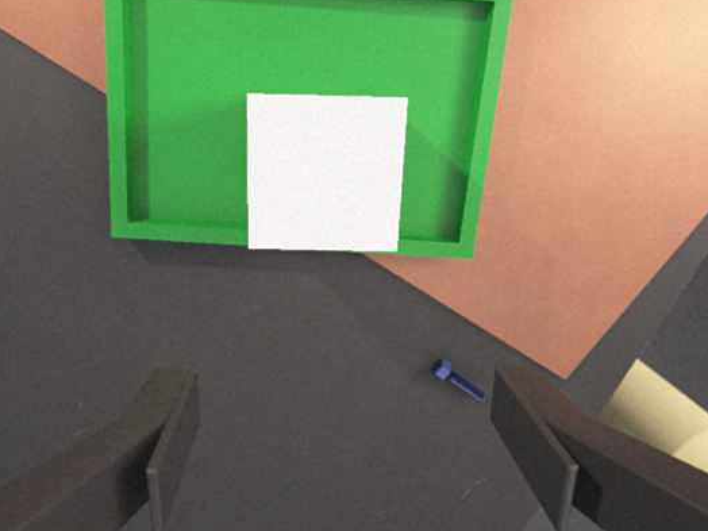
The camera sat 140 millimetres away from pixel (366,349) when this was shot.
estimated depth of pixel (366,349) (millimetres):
140
